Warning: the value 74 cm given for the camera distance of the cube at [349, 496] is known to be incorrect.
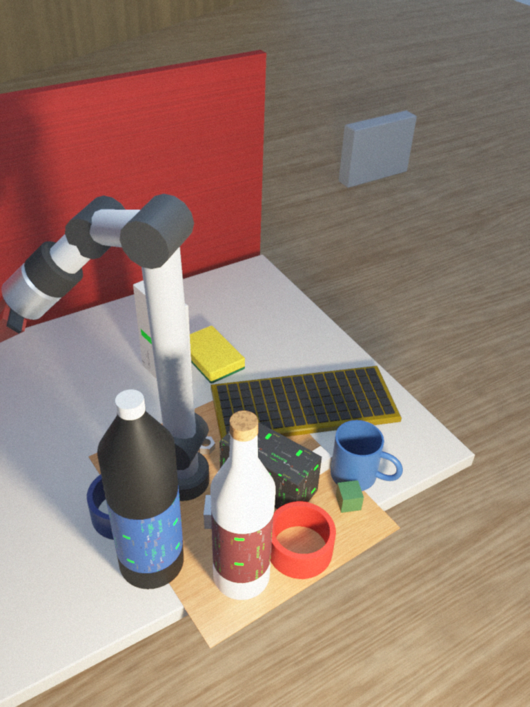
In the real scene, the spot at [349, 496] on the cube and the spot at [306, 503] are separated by 7.2 cm, point to point.
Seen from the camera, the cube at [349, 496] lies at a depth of 100.3 cm.
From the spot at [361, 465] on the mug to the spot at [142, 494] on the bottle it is 35.6 cm.
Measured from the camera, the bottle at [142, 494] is 78.6 cm away.
